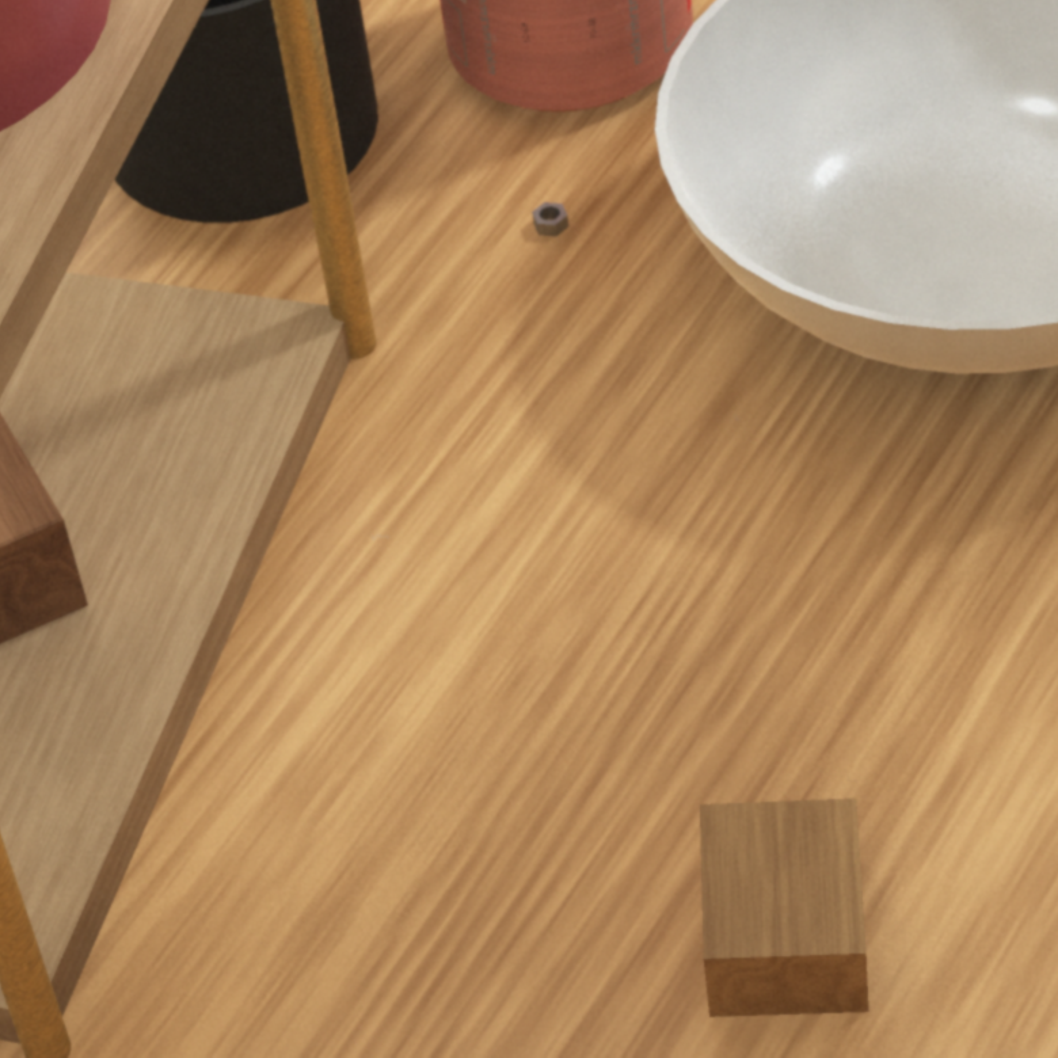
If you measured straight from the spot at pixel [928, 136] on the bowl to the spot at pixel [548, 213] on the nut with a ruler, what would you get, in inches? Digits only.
4.6
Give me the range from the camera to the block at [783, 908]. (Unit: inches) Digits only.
33
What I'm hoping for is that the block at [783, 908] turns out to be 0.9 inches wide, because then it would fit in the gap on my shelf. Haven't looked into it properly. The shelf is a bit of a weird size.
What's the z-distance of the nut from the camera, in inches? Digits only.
41.5
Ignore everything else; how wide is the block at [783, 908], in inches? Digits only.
1.5
